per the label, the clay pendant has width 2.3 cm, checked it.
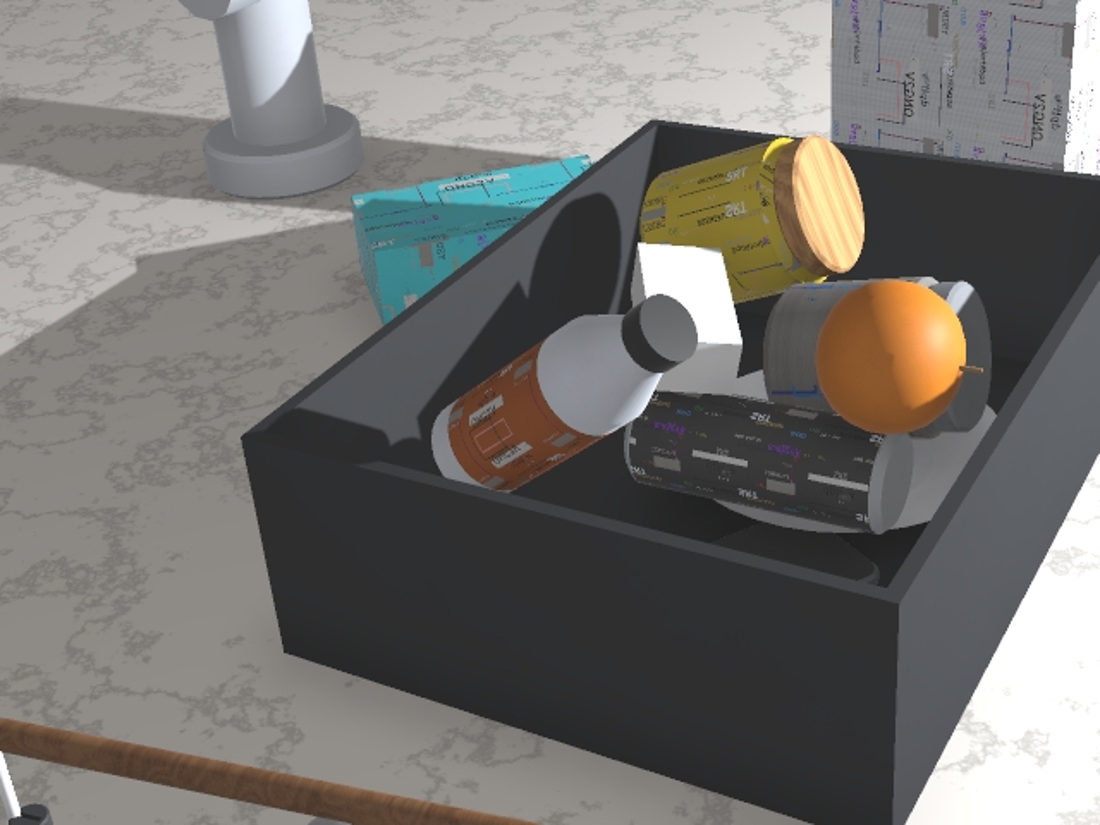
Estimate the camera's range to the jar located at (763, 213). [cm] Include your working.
True size ≈ 10.3 cm
Edges: (678, 245), (858, 193)
Apparent size = √((858 − 678)² + (245 − 193)²) = 187 px
Focal length ≈ 1690 px
Distance = focal length × true size ÷ apparent size = 1690 × 10.3 ÷ 187 = 93.1 cm
